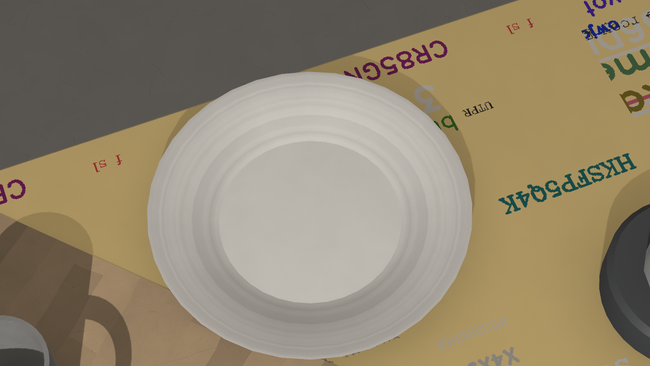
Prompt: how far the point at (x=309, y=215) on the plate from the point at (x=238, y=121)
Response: 8.7 cm

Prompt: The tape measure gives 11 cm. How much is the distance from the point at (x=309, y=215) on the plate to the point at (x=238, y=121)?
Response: 11 cm

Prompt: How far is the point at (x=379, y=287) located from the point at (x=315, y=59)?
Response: 146.1 cm

